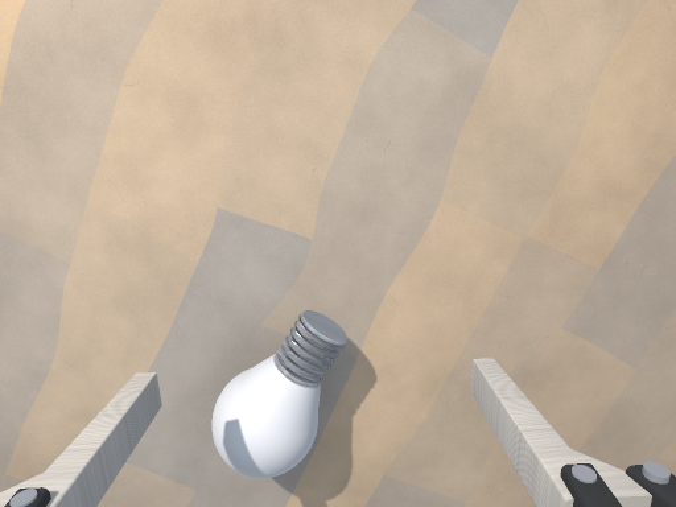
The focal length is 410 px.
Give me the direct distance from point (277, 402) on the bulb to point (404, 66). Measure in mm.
Straight line: 162 millimetres.
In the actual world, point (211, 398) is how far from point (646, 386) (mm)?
Roughly 244 millimetres in a straight line.
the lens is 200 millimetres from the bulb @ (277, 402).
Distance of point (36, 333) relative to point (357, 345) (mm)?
184 millimetres
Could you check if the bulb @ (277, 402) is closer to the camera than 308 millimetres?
Yes
